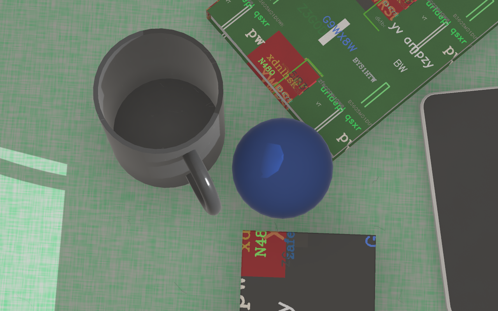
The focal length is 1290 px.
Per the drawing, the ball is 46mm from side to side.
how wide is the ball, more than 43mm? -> yep
